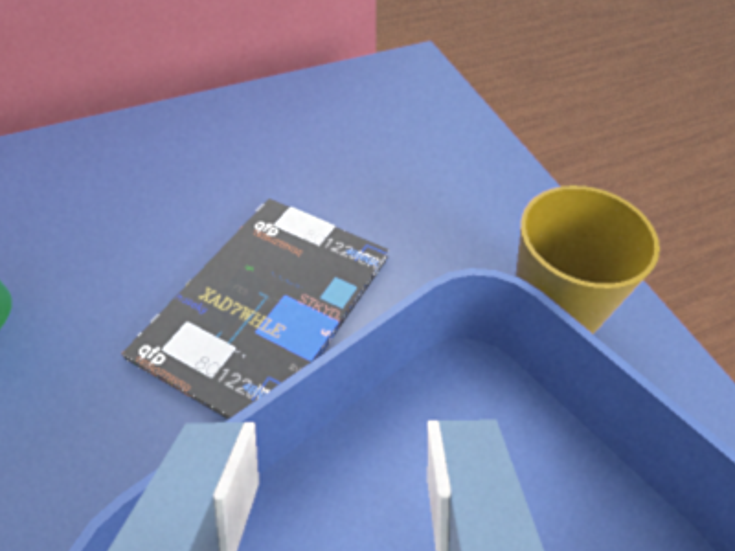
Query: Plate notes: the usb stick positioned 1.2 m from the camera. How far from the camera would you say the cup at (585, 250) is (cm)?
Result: Estimated at 43 centimeters.
